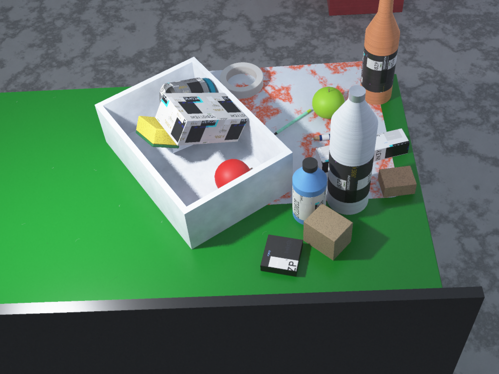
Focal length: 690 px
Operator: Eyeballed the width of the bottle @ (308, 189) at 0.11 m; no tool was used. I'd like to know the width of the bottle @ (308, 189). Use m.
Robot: I'd put it at 0.07 m.
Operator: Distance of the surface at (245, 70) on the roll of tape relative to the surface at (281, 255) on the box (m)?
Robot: Straight line: 0.57 m.
